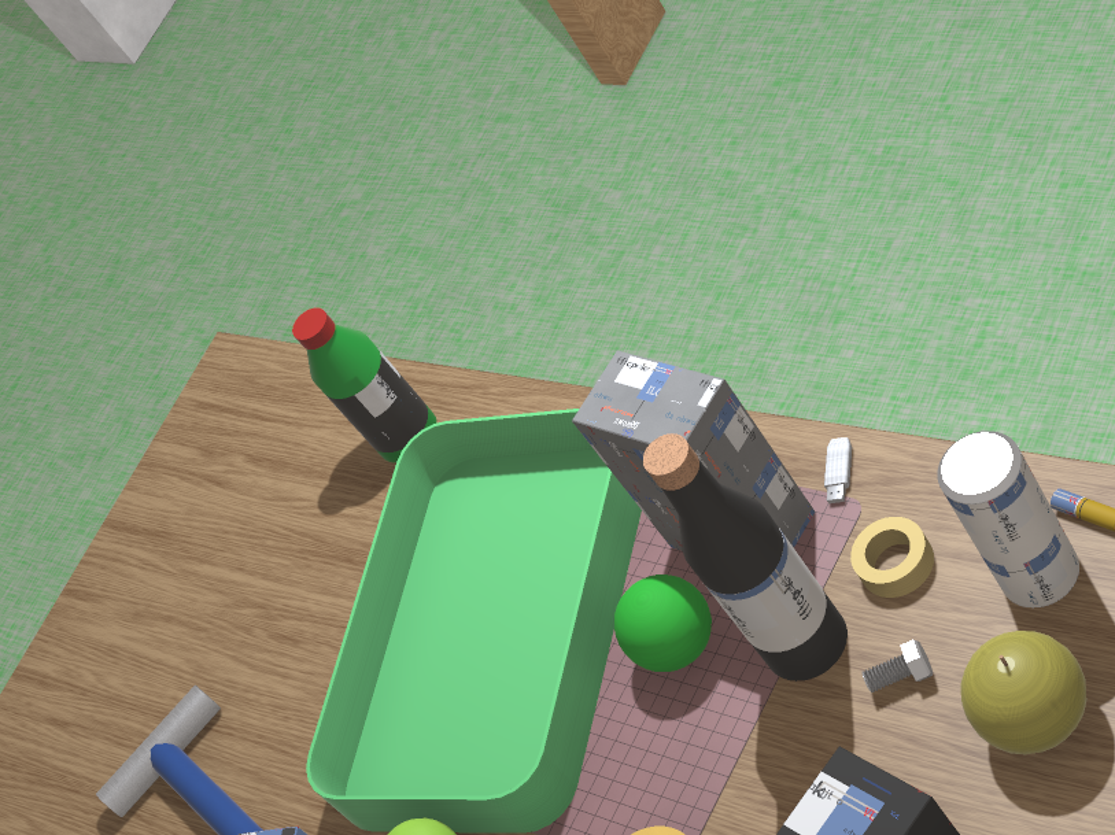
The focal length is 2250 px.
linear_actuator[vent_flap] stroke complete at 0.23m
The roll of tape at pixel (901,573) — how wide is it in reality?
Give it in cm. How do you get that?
Distance ≈ 150.7 cm
Edge pixels: (860, 578), (924, 536)
Apparent size = sqrt((924 - 860)^2 + (578 - 536)^2) = 77 px
Physical size = distance * apparent size / focal length = 150.7 * 77 / 2250 = 5.2 cm
